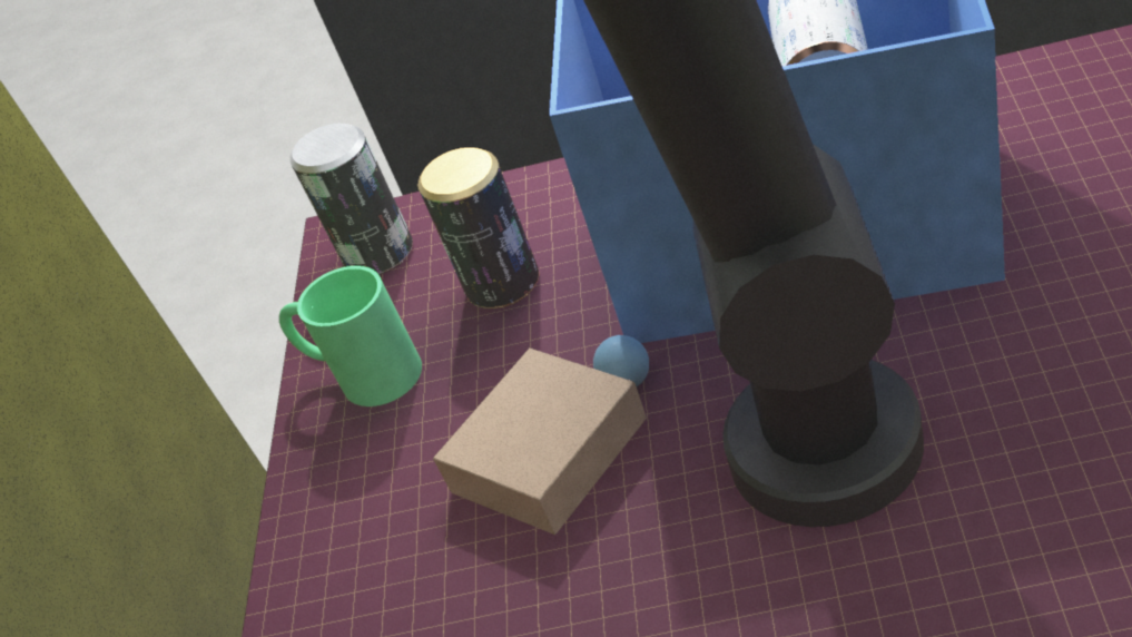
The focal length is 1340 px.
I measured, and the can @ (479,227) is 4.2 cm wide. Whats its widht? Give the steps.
Actual size ≈ 4.2 cm, as given
There's nothing to calculate: the width is 4.2 cm.
